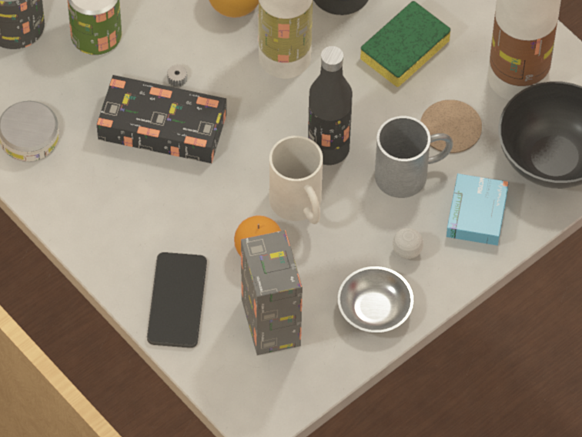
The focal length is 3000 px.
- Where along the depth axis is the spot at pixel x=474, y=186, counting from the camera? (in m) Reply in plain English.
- The camera is separated from the spot at pixel x=474, y=186 by 4.18 m.
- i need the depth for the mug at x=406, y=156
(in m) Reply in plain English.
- The depth of the mug at x=406, y=156 is 4.24 m.
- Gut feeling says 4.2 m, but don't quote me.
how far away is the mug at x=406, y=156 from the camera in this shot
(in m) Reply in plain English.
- The mug at x=406, y=156 is at a depth of 4.24 m.
